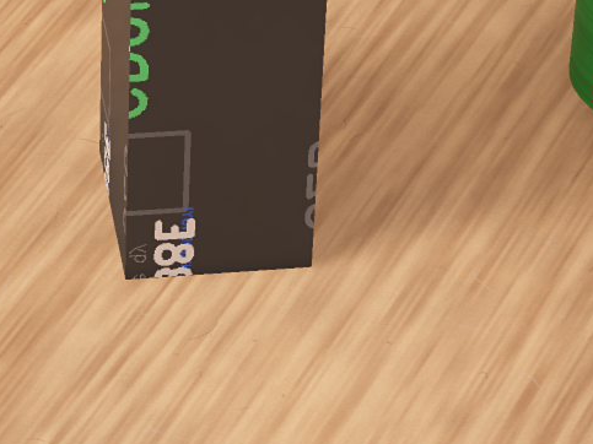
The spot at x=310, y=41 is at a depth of 1.24 m.
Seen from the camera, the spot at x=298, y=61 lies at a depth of 1.24 m.
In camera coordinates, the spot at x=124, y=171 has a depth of 1.26 m.
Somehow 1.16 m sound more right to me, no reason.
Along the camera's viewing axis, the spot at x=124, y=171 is 1.26 m out.
